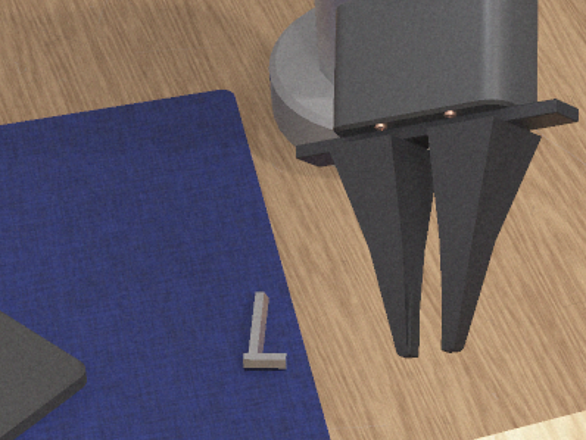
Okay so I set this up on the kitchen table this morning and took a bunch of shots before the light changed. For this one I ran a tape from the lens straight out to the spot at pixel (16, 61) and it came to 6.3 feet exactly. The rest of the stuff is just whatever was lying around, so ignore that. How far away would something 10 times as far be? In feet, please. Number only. 63
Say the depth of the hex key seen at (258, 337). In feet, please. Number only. 5.6
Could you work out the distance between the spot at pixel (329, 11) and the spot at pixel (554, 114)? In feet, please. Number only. 1.8
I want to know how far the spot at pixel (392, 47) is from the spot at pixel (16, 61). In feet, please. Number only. 2.1
